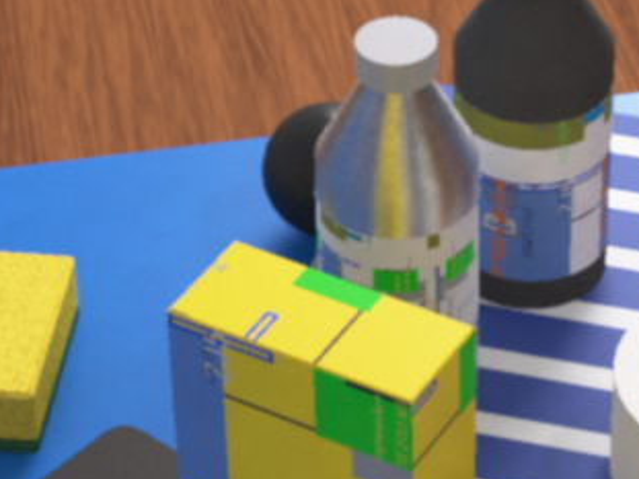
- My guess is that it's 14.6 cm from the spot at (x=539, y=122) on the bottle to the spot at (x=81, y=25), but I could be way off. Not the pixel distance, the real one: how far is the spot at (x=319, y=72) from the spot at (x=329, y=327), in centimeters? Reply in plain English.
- Between the spot at (x=319, y=72) and the spot at (x=329, y=327), the distance is 188.8 cm.
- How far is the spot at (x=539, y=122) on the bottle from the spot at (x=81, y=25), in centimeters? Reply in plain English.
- The direct distance between the spot at (x=539, y=122) on the bottle and the spot at (x=81, y=25) works out to 176.4 cm.
